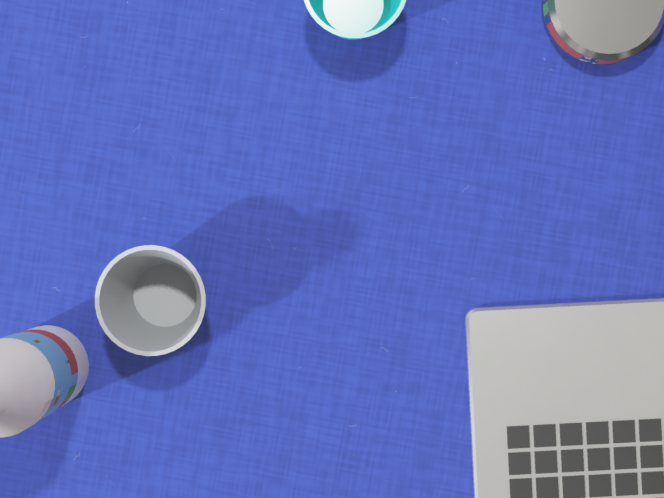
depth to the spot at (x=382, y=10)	928 mm
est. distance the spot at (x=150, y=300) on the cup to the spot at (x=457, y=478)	259 mm
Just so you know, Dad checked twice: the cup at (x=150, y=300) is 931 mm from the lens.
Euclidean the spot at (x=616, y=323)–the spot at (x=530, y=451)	110 mm
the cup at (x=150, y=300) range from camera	931 mm
